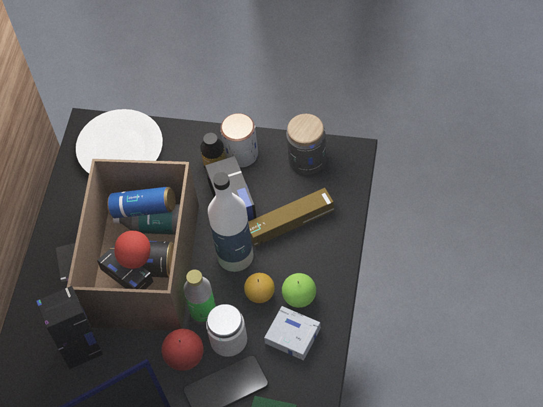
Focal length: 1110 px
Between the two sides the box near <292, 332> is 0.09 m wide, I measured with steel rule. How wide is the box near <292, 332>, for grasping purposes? 0.09 m
